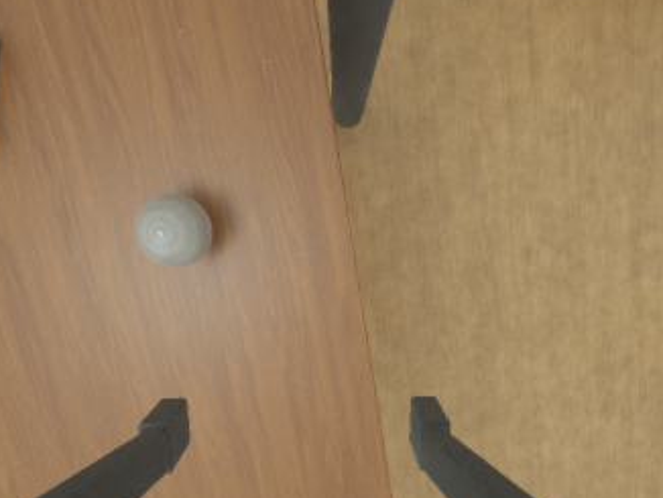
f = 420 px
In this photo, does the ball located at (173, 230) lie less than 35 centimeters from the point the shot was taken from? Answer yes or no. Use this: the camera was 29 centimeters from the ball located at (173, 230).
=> yes
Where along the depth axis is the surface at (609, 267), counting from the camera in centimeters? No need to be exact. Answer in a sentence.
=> In camera coordinates, the surface at (609, 267) has a depth of 107 centimeters.
